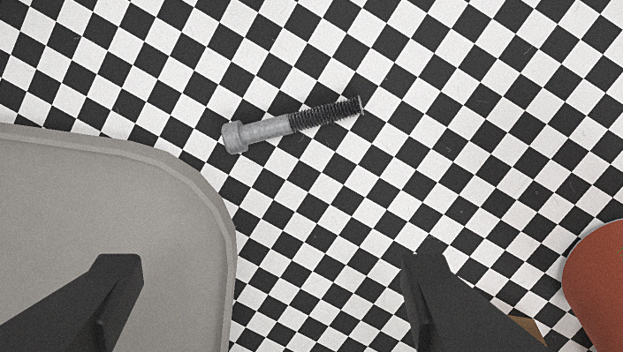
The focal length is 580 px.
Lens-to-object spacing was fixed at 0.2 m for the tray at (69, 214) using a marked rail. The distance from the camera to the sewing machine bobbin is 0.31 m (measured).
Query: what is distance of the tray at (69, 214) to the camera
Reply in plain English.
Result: The range from the camera to the tray at (69, 214) is 0.2 m.
